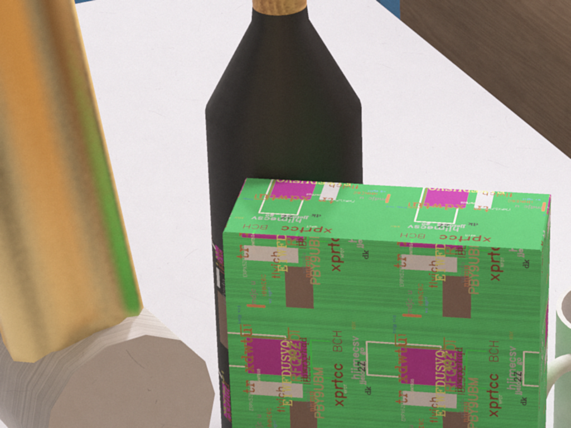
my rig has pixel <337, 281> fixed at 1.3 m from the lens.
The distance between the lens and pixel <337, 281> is 1.3 m.
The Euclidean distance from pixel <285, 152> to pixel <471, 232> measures 0.13 m.
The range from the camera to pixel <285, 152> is 1.35 m.
